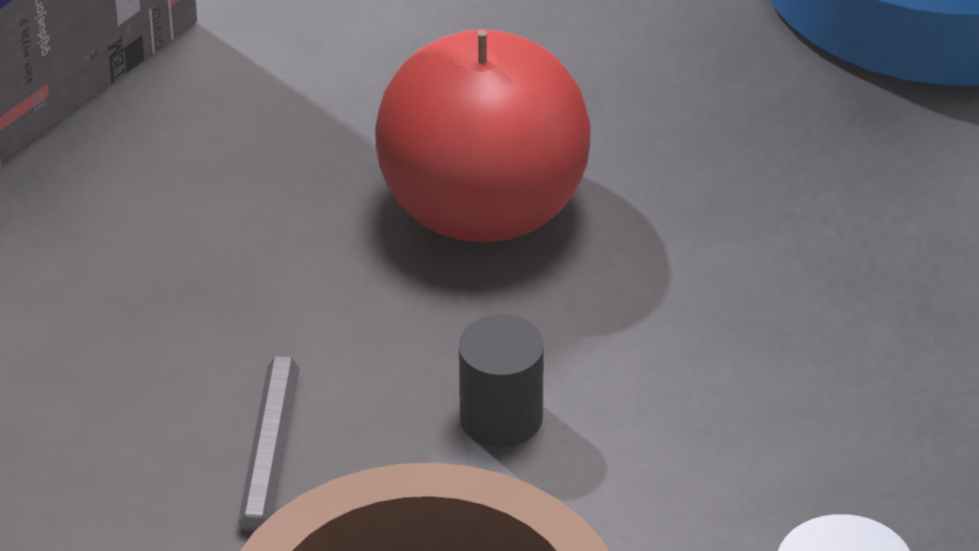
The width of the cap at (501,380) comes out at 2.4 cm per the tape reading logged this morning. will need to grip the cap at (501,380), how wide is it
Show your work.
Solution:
Real size ≈ 2.4 cm, as given
No estimate is needed, so the answer is 2.4 cm.
